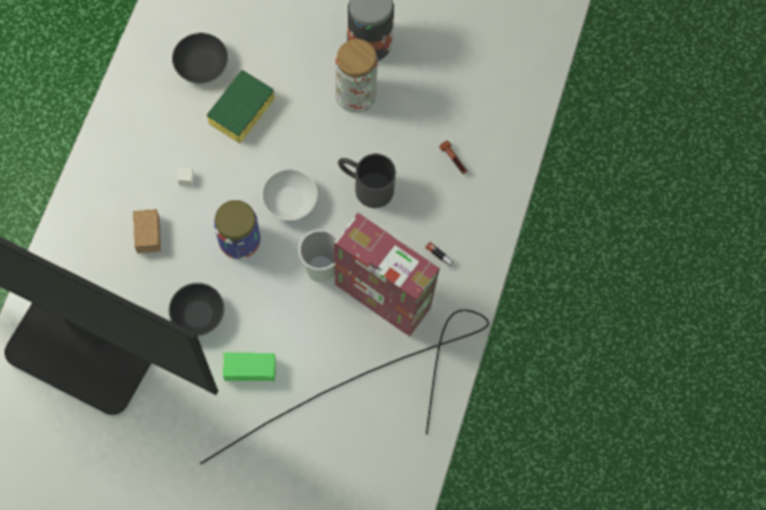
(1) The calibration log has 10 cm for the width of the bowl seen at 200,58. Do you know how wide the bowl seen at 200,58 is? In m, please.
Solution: 0.1 m
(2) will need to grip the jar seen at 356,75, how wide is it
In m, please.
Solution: about 0.07 m
